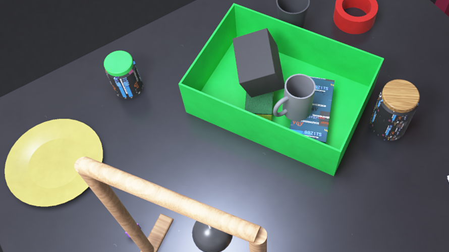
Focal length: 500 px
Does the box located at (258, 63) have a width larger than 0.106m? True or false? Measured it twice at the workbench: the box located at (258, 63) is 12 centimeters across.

True

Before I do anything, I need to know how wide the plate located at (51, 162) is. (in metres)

Roughly 0.258m

